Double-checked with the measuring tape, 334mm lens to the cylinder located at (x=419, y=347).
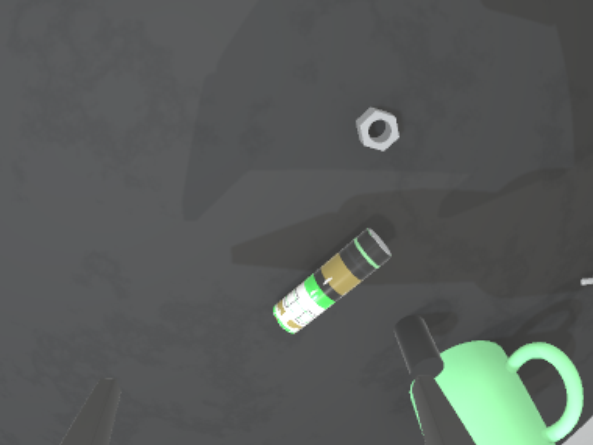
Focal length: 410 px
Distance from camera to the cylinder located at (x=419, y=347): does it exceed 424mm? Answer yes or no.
no

